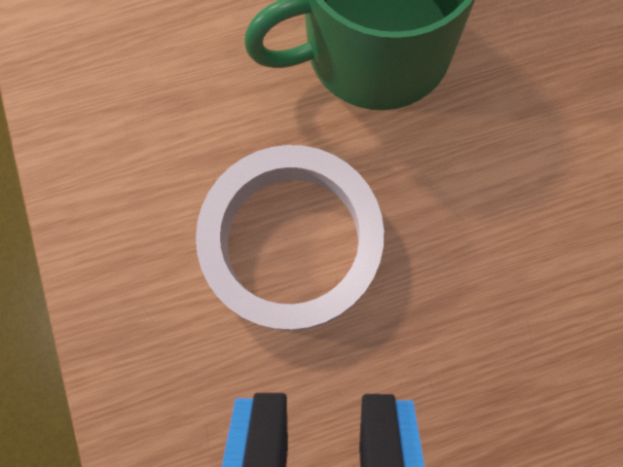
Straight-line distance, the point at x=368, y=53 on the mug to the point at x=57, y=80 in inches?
About 7.9 in
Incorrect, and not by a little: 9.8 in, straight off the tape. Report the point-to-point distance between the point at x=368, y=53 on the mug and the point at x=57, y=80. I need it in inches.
9.8 in
